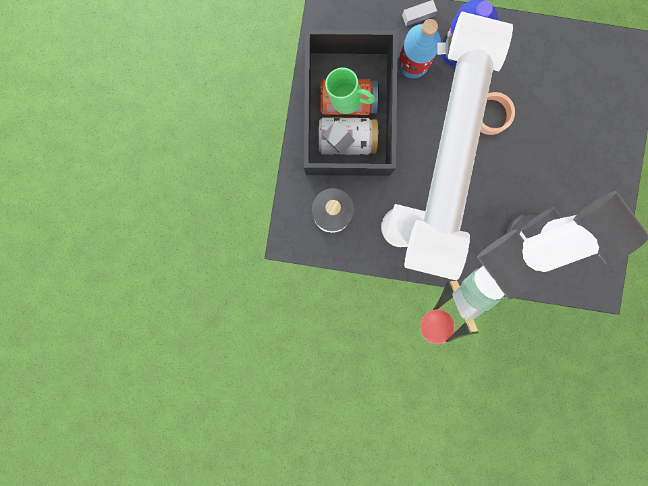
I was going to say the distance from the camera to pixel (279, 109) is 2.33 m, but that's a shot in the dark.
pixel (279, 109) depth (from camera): 2.55 m.
